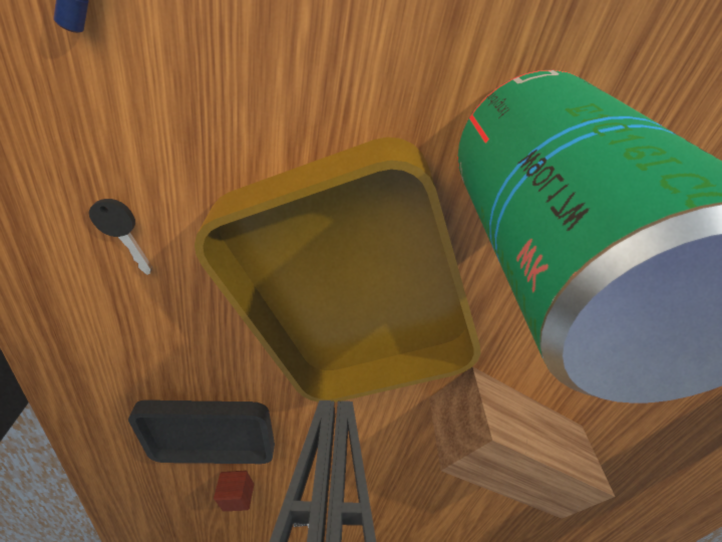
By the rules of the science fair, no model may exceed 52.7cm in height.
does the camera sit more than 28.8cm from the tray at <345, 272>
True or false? false
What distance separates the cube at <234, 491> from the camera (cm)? 37.1
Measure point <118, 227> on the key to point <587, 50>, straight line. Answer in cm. 23.7
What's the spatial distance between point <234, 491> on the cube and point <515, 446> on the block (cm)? 25.2
